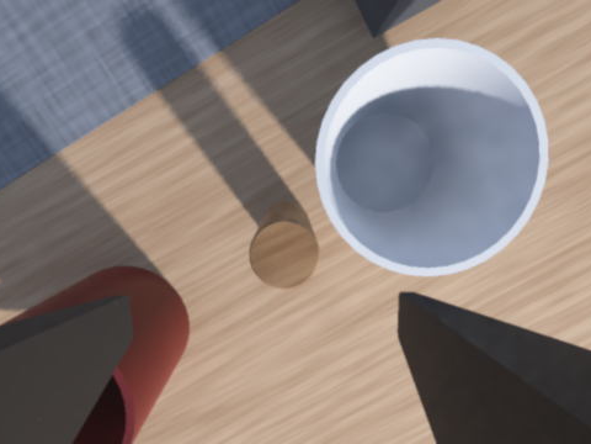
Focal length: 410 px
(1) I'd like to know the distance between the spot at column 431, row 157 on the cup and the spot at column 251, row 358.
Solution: Around 0.145 m
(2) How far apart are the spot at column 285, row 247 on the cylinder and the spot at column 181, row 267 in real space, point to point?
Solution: Around 0.097 m
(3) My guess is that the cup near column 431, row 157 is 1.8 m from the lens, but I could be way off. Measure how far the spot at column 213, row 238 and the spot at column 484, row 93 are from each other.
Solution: Around 0.144 m
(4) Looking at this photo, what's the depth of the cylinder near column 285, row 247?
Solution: Around 0.145 m
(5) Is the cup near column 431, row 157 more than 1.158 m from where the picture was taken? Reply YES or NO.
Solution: NO
